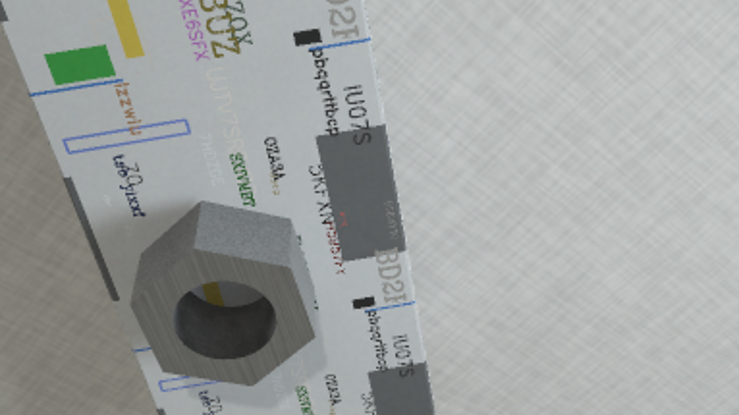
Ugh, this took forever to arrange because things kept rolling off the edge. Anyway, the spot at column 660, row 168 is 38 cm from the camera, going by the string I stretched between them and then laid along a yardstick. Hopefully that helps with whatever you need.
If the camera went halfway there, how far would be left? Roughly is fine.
19 cm
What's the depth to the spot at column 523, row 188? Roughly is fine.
Approx. 38 cm
